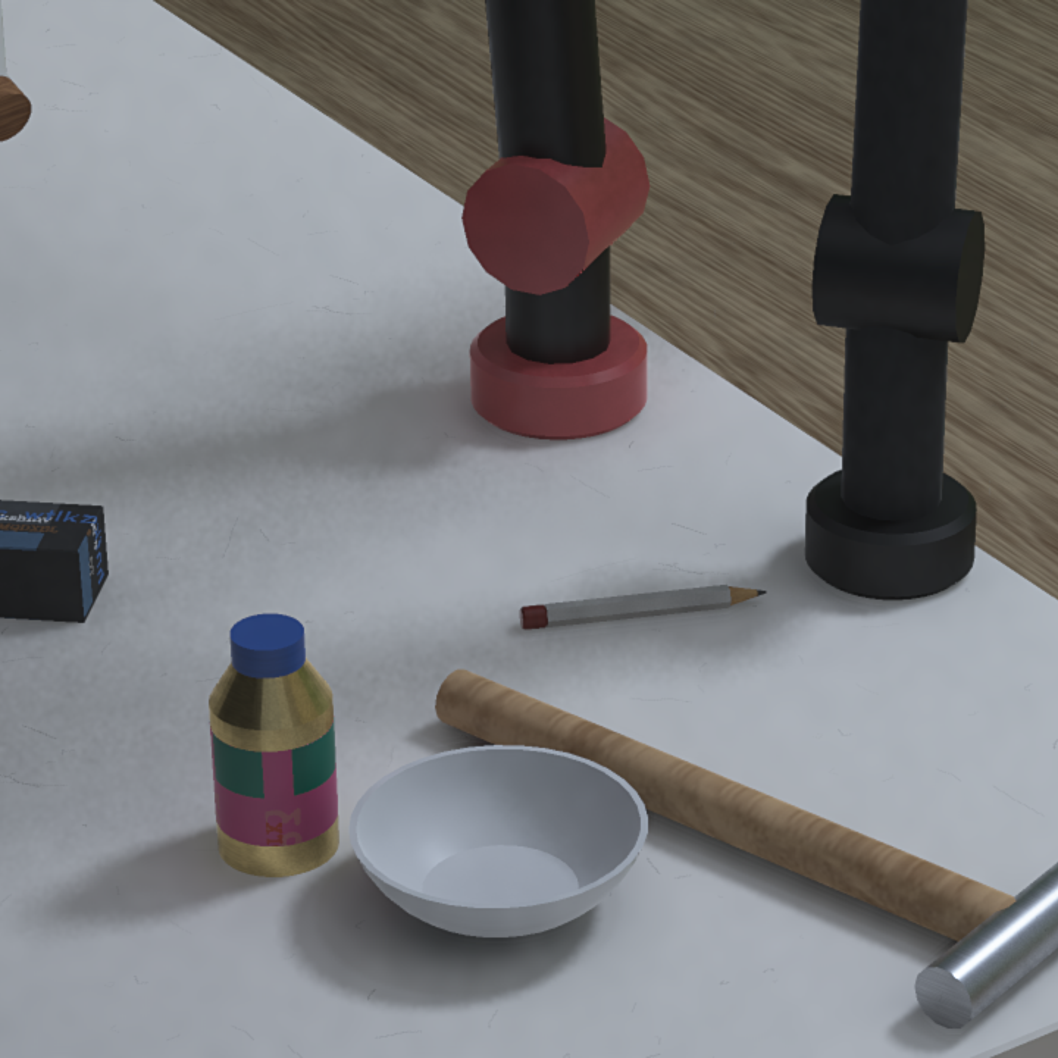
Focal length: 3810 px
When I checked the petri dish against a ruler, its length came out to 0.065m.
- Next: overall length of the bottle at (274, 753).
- 0.1m
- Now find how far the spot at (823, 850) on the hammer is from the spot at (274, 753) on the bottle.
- 0.2m
